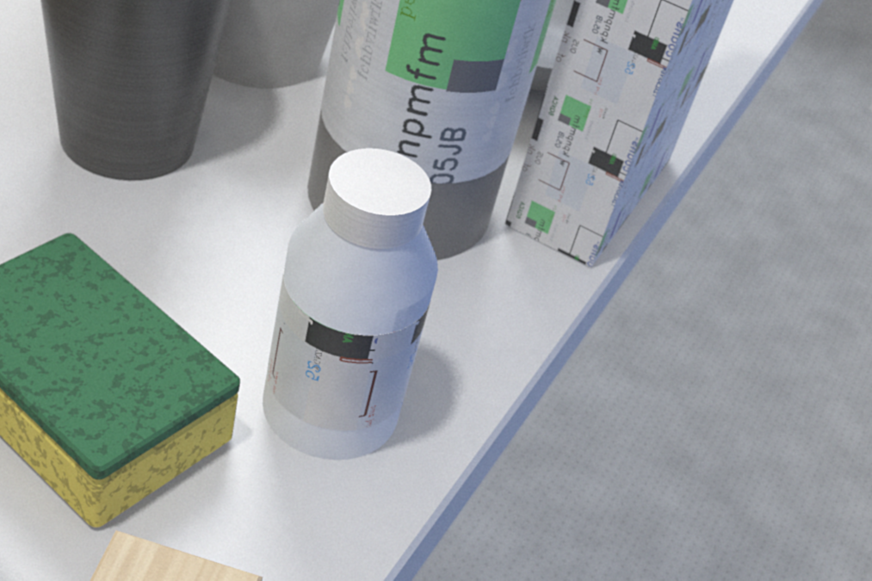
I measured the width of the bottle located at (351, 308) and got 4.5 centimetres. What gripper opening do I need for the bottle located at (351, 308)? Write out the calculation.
True size ≈ 4.5 cm (your figure)
No estimate is needed, so the answer is 4.5 cm.
